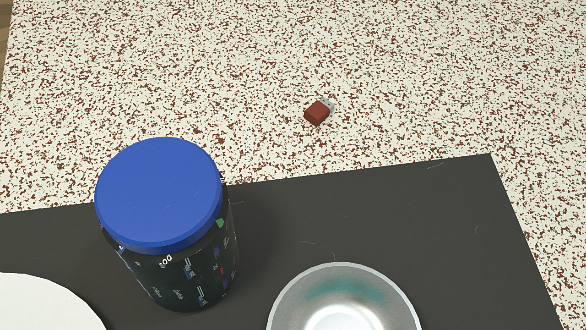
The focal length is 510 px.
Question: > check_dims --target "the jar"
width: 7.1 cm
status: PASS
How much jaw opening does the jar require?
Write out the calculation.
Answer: Actual span = 7.1 cm (given)
There's nothing to calculate: the width is 7.1 cm.
